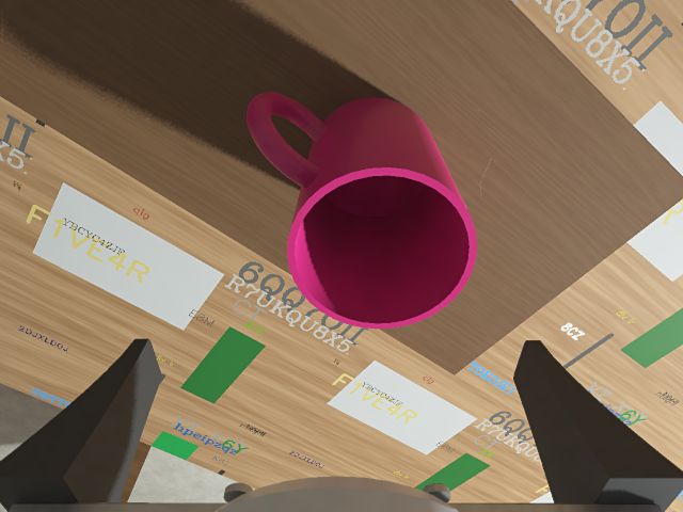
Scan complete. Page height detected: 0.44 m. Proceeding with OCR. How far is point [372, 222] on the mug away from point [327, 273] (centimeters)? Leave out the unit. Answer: 7.4
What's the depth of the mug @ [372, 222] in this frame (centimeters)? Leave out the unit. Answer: 27.6
